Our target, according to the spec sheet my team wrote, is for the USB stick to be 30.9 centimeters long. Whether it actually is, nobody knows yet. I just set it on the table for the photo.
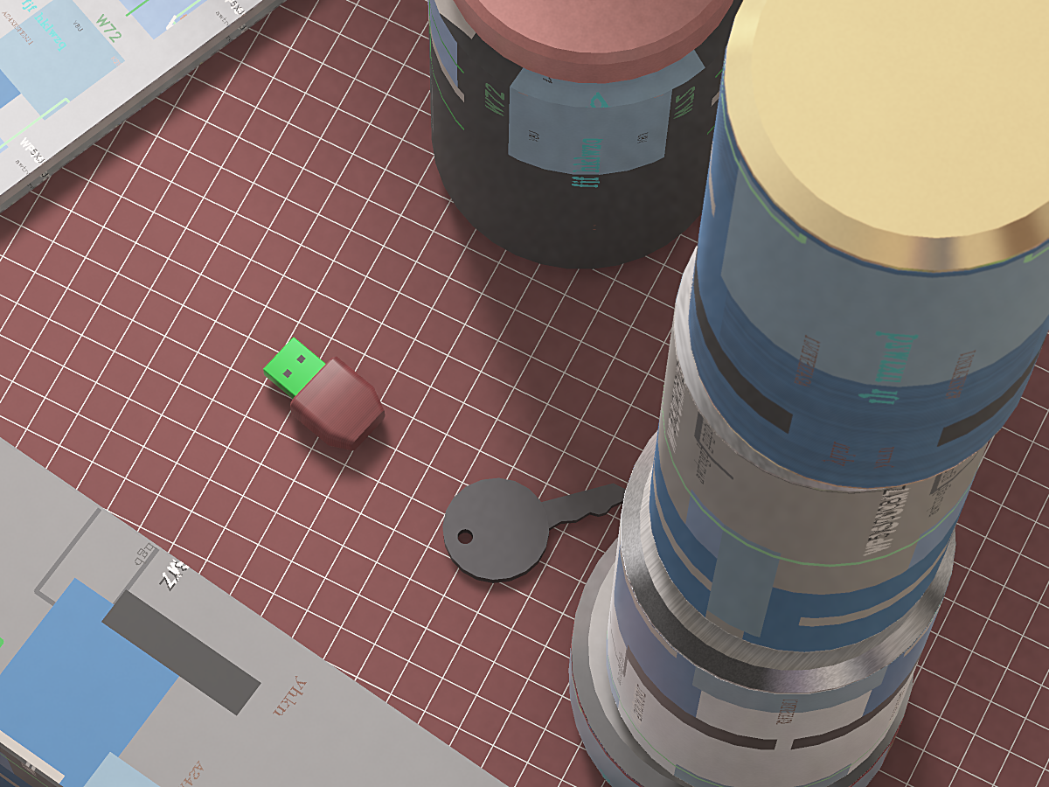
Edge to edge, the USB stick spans 1.9 centimeters.
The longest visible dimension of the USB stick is 3.3 centimeters.
